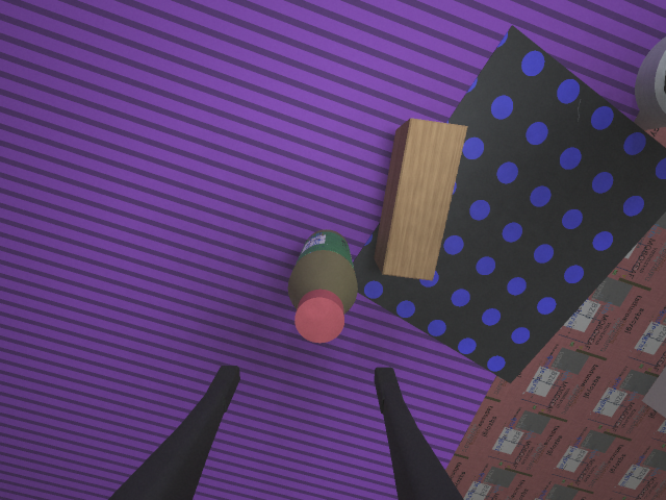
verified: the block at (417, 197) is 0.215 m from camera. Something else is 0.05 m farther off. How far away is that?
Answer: 0.265 m
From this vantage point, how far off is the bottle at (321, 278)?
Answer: about 0.162 m
